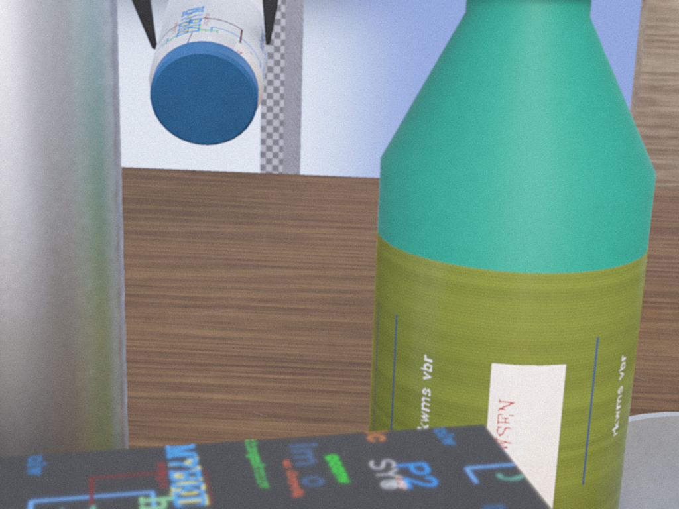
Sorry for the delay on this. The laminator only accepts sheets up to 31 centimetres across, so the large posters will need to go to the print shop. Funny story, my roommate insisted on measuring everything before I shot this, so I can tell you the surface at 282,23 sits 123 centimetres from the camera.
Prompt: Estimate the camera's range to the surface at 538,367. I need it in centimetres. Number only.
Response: 17.2

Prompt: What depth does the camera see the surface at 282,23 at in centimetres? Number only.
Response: 123

